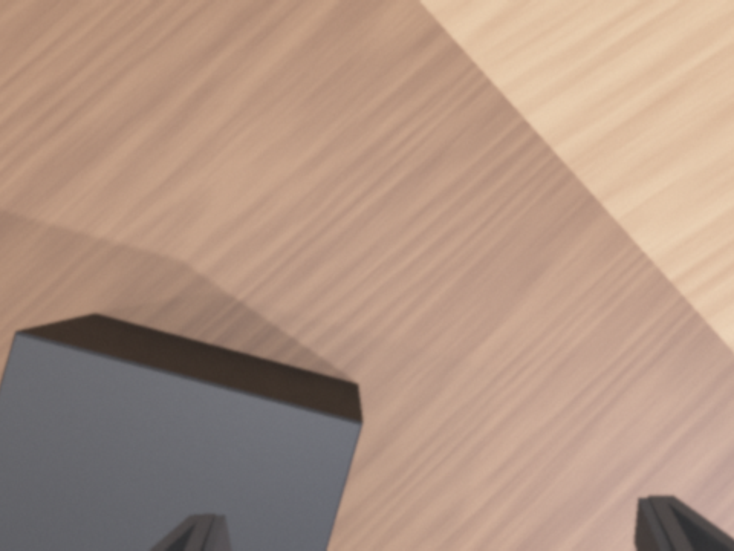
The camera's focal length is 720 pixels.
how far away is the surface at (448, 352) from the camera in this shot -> 270 millimeters
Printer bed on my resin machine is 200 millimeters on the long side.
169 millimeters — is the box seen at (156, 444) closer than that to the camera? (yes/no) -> no
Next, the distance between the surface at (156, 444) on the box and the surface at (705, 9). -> 250 millimeters
